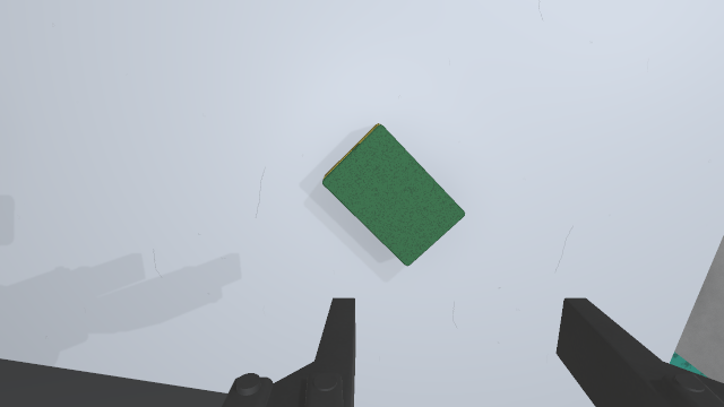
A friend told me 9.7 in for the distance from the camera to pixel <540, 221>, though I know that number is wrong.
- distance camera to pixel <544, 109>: 11.4 in
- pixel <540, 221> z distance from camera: 12.2 in
